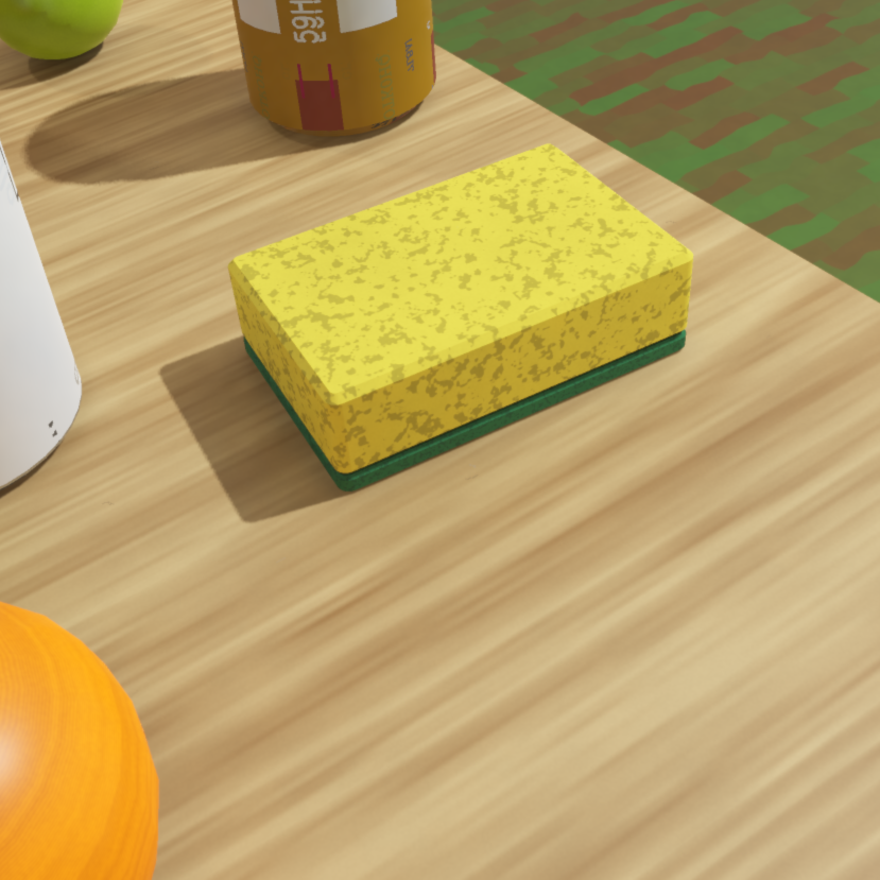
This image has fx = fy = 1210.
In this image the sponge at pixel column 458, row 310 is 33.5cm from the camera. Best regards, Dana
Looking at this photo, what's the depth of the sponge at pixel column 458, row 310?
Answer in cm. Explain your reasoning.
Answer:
Distance from the camera ≈ 33.5 cm, as given
There's nothing to calculate: the depth is 33.5 cm.
